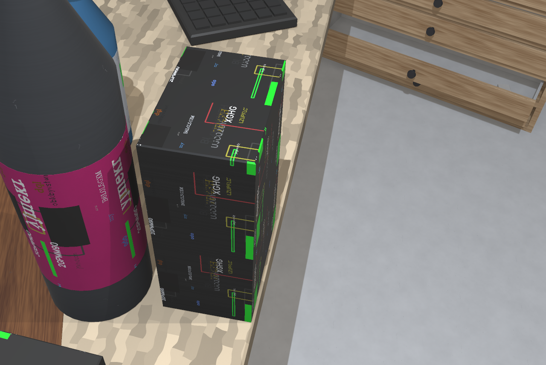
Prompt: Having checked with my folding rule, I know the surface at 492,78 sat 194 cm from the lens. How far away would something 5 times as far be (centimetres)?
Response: 970

